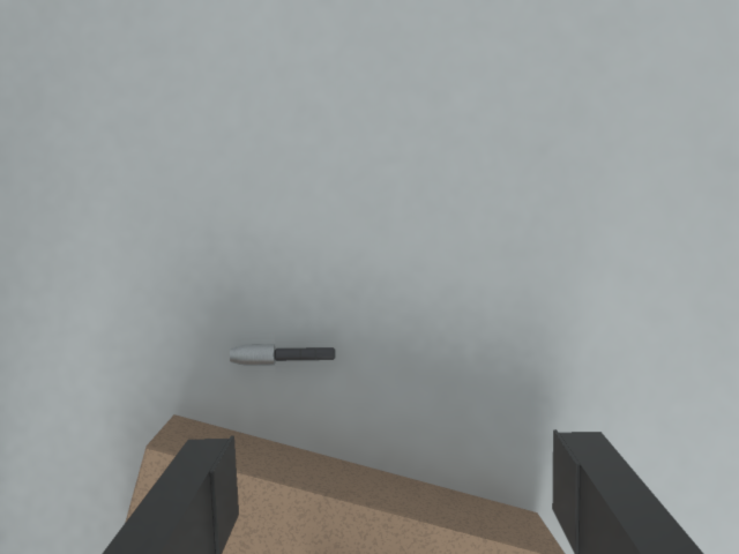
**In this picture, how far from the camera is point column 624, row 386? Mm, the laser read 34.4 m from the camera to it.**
Roughly 34.4 centimeters. The 34.4 m figure must have the wrong number or unit.

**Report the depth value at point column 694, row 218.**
33.9 centimeters from the camera.

